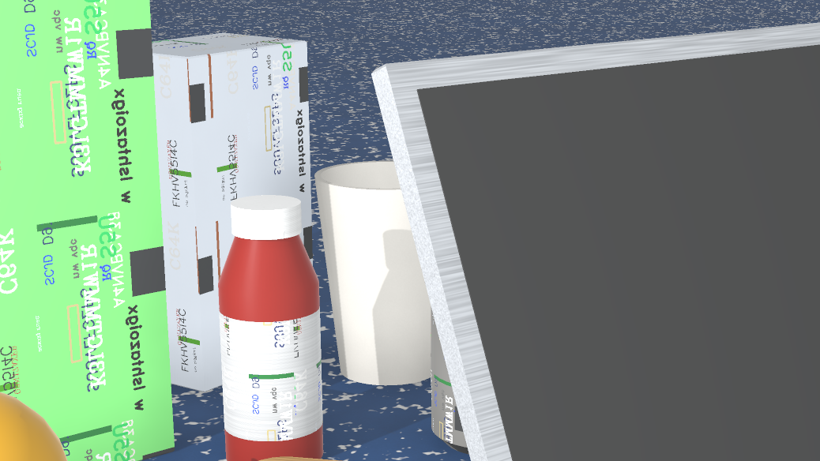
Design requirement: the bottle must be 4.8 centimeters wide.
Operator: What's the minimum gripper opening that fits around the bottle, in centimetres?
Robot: 4.3cm
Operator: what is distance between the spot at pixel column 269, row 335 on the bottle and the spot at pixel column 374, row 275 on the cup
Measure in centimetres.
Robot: 11.6cm
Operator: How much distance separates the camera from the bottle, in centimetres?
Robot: 65cm
